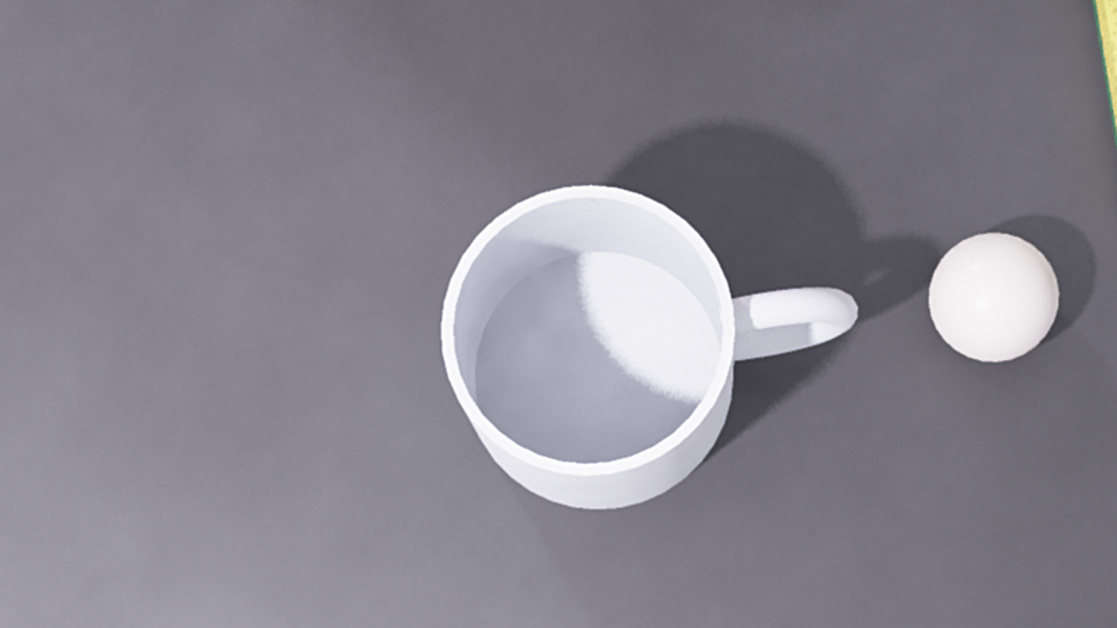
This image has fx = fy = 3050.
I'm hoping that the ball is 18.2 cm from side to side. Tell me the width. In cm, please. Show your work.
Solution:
Depth ≈ 89.8 cm
Edges: (929, 297), (1057, 297)
Apparent size = 1057 − 929 = 128 px
True size = depth × apparent size ÷ focal length = 89.8 × 128 ÷ 3050 = 3.8 cm
